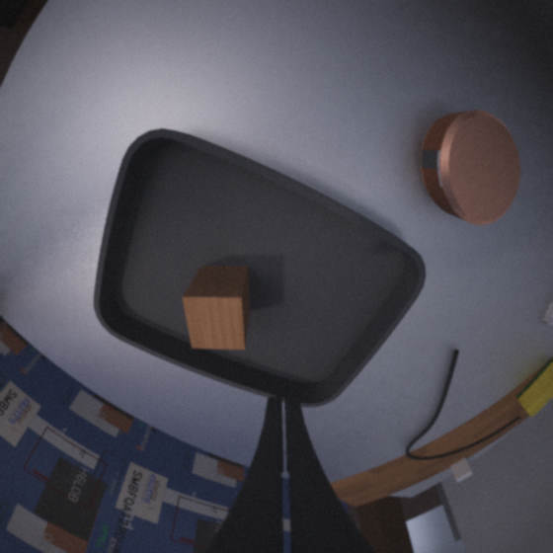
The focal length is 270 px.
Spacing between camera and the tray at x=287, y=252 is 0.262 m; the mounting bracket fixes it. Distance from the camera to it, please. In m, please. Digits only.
0.262
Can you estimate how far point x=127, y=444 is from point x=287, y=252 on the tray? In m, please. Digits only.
0.682
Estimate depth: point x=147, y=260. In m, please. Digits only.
0.263
